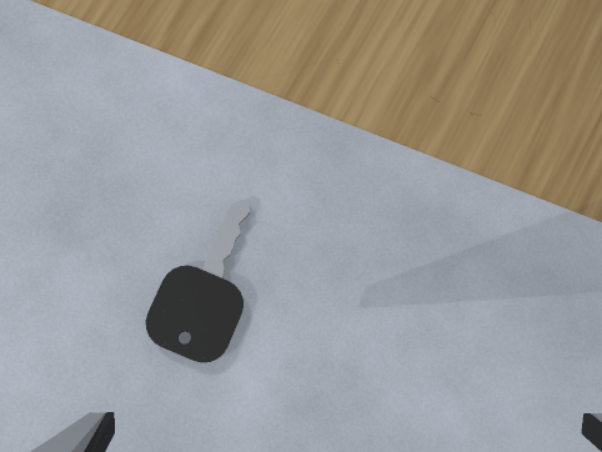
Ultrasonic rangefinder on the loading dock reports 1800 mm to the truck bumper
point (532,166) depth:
216 mm
